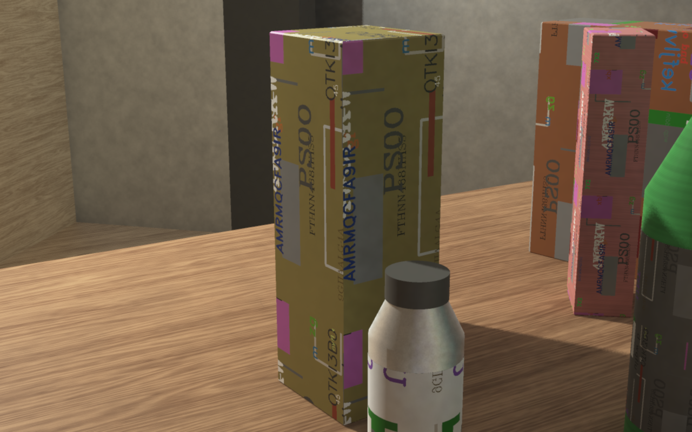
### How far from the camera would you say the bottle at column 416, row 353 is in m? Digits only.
0.426

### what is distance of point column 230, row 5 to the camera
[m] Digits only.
3.305

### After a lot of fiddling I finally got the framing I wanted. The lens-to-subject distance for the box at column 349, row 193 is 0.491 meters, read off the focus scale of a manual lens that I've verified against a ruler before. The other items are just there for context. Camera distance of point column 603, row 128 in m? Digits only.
0.64

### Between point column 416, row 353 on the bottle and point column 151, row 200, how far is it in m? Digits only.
3.629

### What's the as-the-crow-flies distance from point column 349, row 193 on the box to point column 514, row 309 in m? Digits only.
0.247

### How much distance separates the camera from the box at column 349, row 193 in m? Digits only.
0.491

